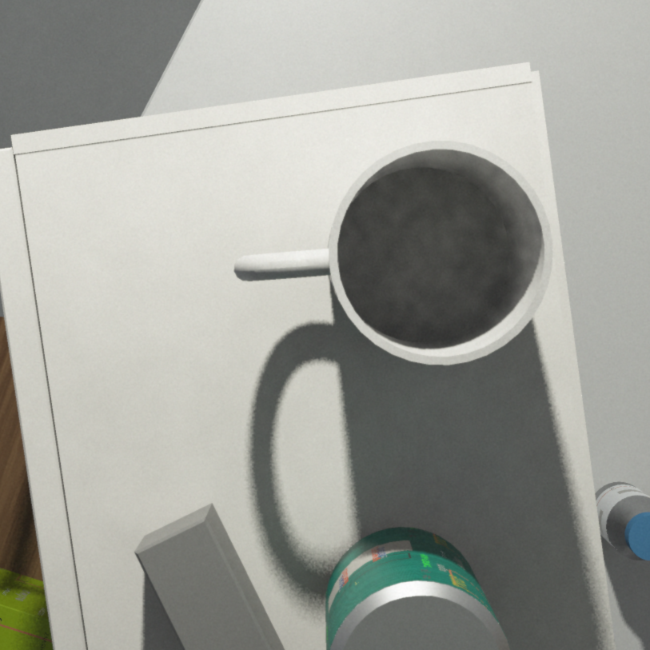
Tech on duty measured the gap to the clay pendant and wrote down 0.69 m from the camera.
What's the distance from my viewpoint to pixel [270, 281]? 0.659 m.
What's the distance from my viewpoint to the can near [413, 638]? 0.542 m.
